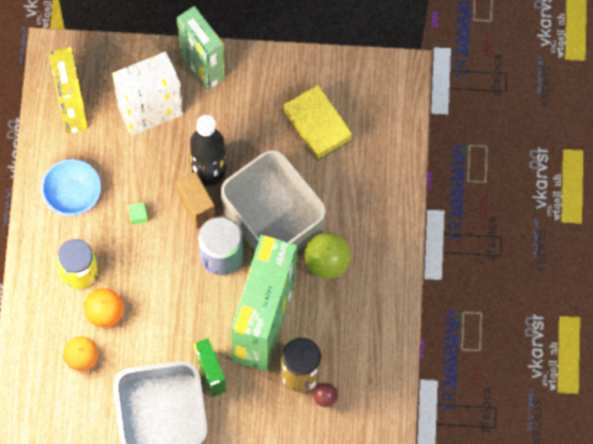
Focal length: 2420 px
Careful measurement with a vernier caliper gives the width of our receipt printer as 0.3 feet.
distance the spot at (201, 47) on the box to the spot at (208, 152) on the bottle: 0.6 feet.
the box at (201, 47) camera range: 13.7 feet.
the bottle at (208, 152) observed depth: 13.5 feet.
